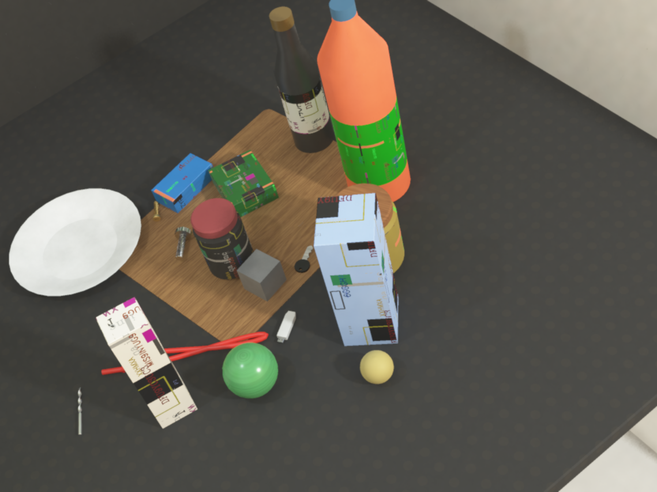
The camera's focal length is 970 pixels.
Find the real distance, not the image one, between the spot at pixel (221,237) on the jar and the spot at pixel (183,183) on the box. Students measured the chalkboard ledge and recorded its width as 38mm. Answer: 193mm
